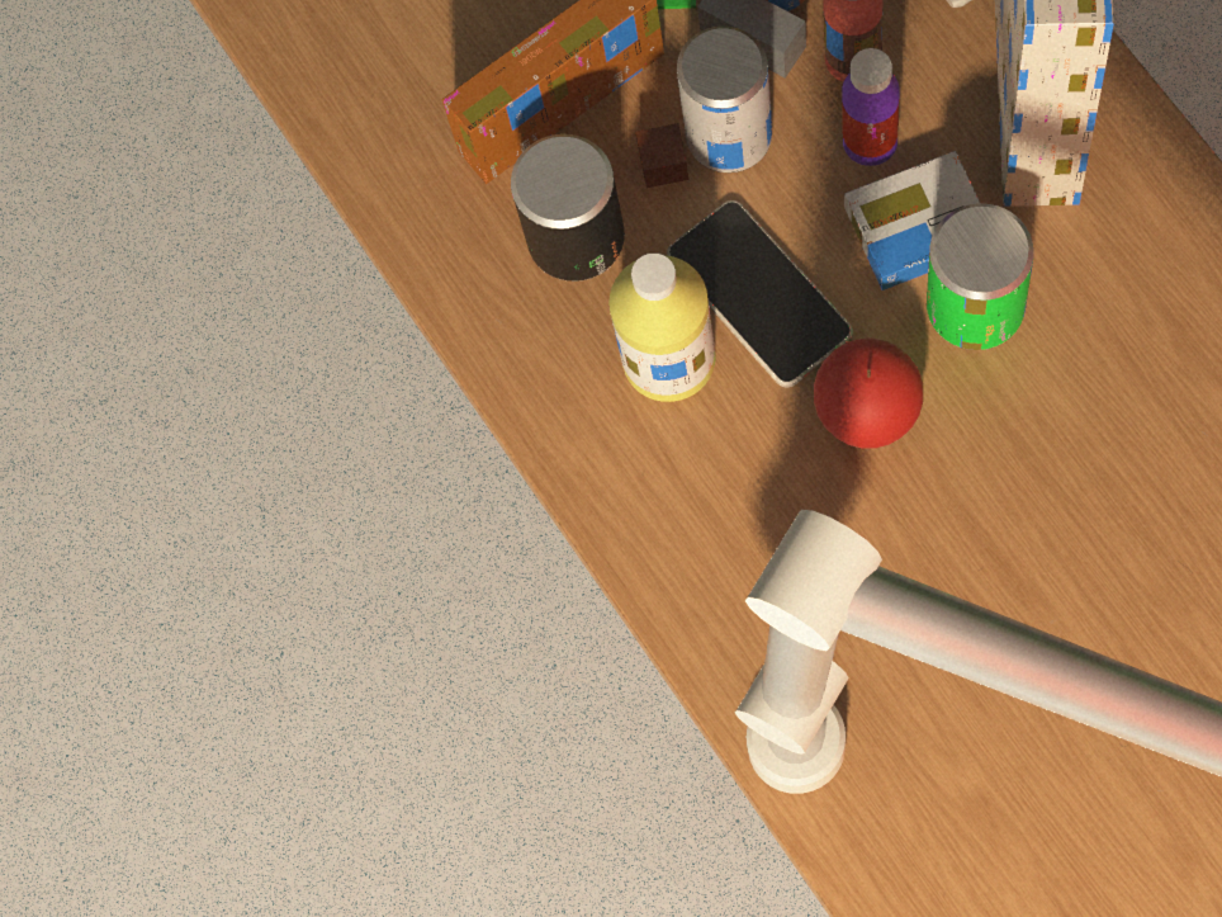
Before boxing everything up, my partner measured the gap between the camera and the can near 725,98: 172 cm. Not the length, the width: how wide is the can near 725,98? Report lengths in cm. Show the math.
Depth ~ 172.0 cm (from the question)
Edge pixels: (680, 102), (769, 95)
Span in pixels = sqrt((769 - 680)**2 + (102 - 95)**2) = 89 px
Focal length ~ 2740 px
Actual span = depth * span in pixels / focal length = 172.0 * 89 / 2740 = 5.6 cm
